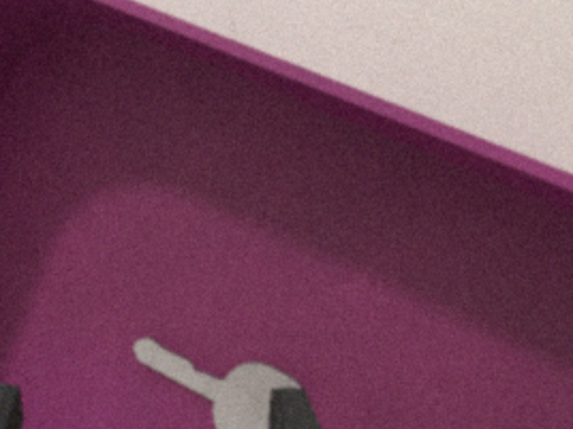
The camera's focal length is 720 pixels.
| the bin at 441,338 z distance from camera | 0.2 m |
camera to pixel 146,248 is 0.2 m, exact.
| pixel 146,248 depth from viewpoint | 0.2 m |
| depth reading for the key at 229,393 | 0.19 m |
